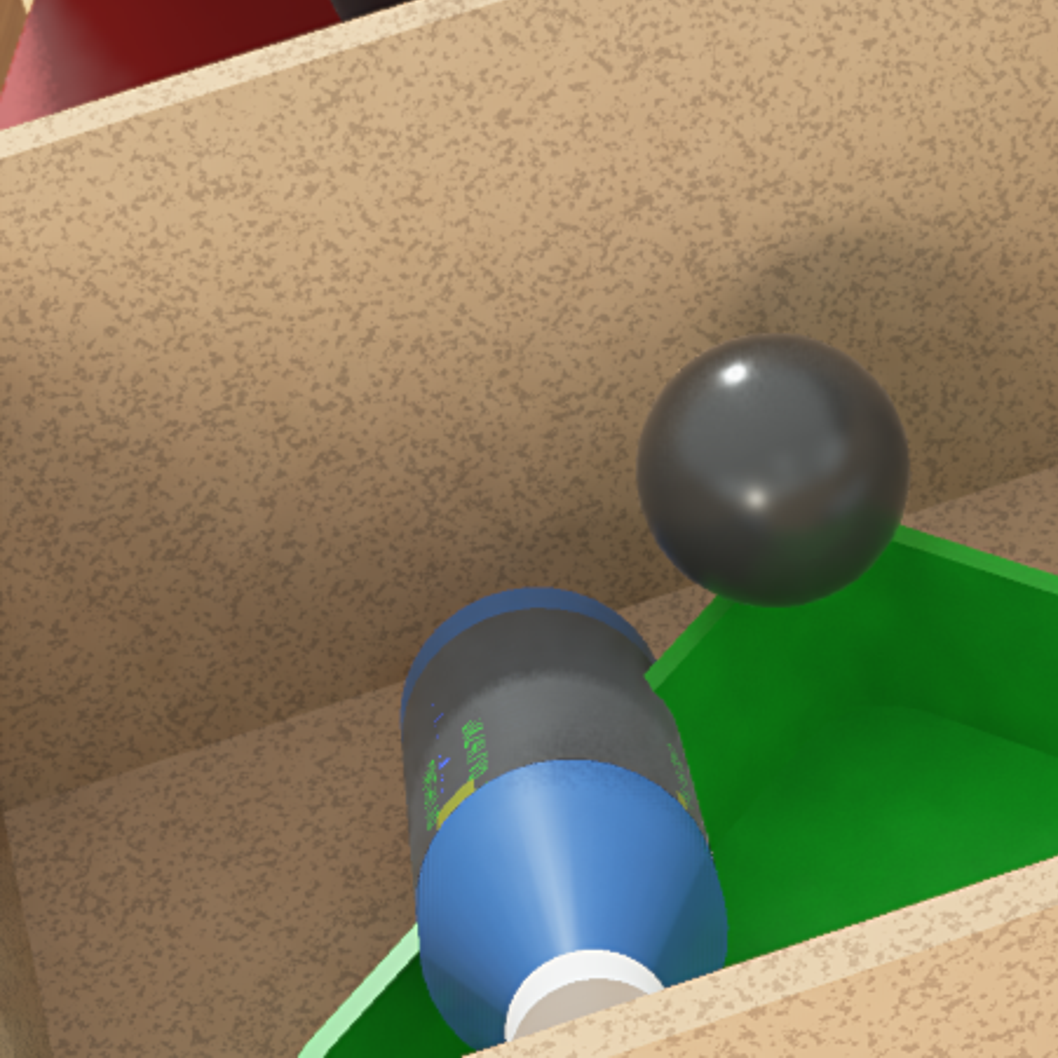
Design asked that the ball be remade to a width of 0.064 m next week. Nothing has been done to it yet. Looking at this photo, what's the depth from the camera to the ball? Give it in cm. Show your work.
True size ≈ 5.5 cm
Opposite edges: (636, 470), (909, 470)
Size in the image = 909 - 636 = 273 px
Focal length ≈ 4300 px
Depth = focal length · true size / size in the image = 4300 · 5.5 / 273 = 86.6 cm
